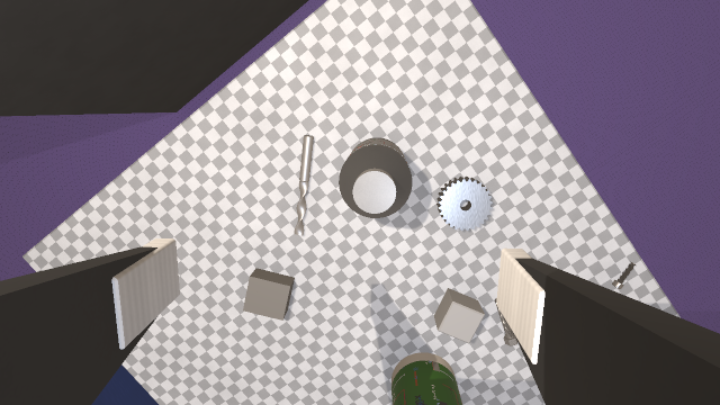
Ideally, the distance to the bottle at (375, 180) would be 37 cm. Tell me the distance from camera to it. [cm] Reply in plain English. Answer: The distance from the camera to the bottle at (375, 180) is 29.6 cm.
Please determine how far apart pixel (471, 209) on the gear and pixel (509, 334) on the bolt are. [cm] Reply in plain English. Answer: As the crow flies, pixel (471, 209) on the gear to pixel (509, 334) on the bolt is 14.2 cm.
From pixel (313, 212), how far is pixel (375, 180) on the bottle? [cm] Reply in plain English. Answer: The direct distance between pixel (375, 180) on the bottle and pixel (313, 212) works out to 15.7 cm.
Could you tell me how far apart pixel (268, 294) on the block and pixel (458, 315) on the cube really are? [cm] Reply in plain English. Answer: A straight line from pixel (268, 294) on the block to pixel (458, 315) on the cube would be 19 cm long.
